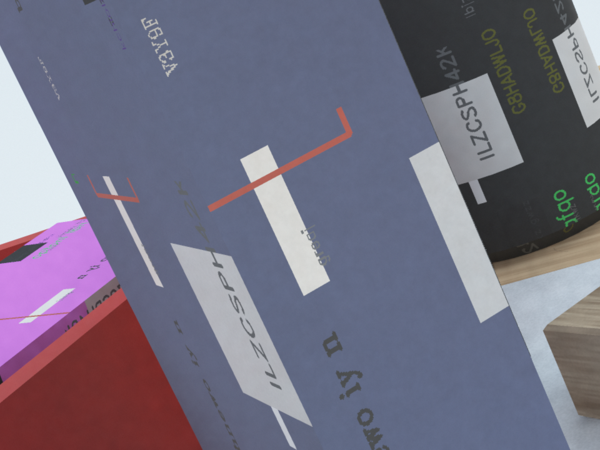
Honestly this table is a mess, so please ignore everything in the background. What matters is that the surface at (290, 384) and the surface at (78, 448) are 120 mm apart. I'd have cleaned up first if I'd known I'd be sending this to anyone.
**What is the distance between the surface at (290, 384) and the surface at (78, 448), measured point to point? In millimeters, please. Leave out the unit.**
120

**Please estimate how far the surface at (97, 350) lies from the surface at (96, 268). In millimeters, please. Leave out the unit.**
71

